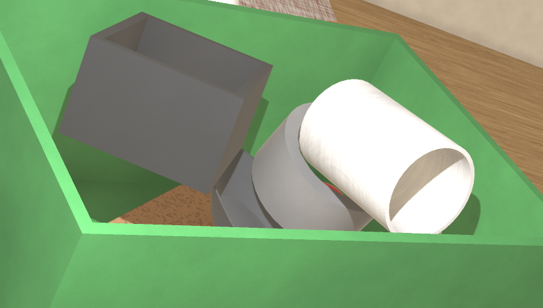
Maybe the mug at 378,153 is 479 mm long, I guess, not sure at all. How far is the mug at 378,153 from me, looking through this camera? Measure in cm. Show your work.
Physical span: about 12.5 cm
Opposite edges: (309, 108), (459, 213)
Span in the image = sqrt((459 - 309)^2 + (213 - 108)^2) = 183 px
Focal length: about 1110 px
Distance = focal length * physical span / span in the image = 1110 * 12.5 / 183 = 75.8 cm
